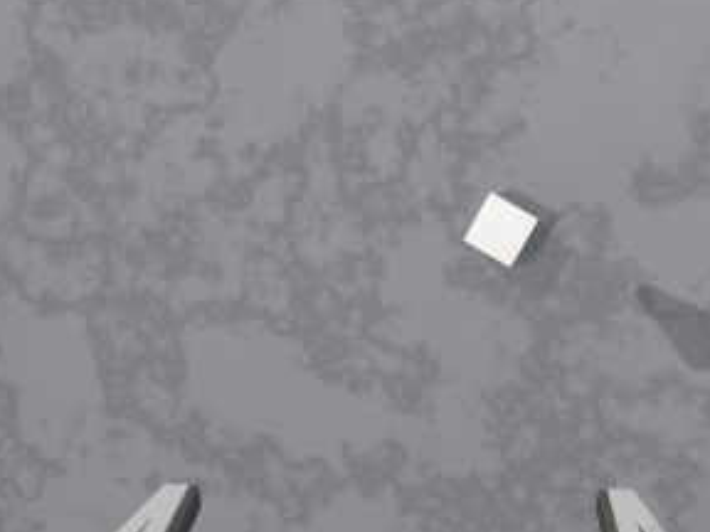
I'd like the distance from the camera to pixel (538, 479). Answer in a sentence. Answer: It's 0.373 m away.
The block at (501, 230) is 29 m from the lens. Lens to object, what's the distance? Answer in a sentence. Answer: Roughly 0.35 m. The 29 m figure must have the wrong number or unit.
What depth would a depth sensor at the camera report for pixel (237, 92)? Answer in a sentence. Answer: The camera is 0.408 m from pixel (237, 92).
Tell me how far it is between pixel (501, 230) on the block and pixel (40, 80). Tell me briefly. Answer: Around 0.25 m, point to point.
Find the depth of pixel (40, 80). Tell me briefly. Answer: Around 0.438 m.
